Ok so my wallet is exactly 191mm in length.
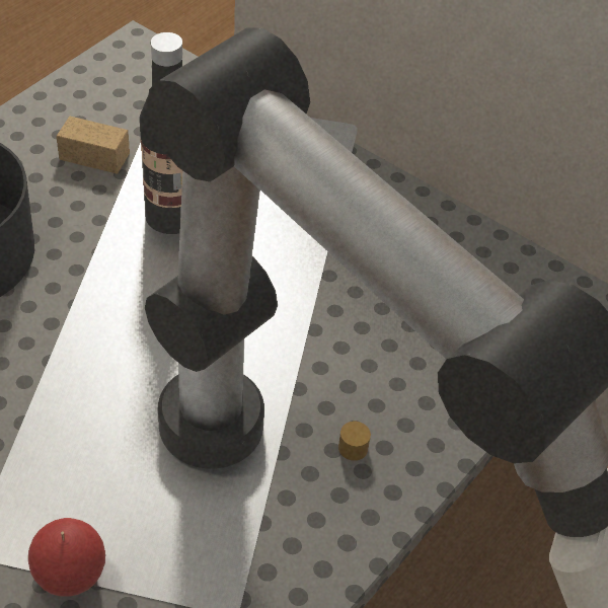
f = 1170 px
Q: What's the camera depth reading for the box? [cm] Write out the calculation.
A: Actual size ≈ 8.3 cm
Edges: (57, 135), (129, 153)
Size in pixels = √((129 - 57)² + (153 - 135)²) = 74 px
Depth = focal length × actual size / size in pixels = 1170 × 8.3 / 74 = 131.2 cm
